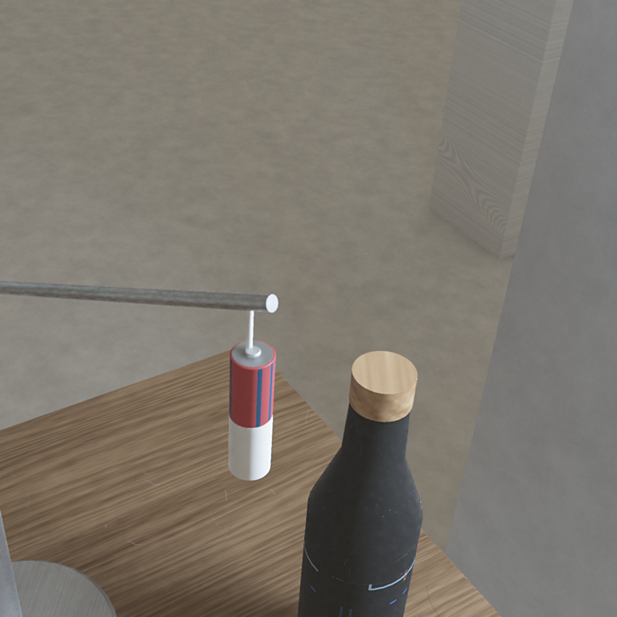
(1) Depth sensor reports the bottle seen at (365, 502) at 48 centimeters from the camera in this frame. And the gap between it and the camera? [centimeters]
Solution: 48 centimeters
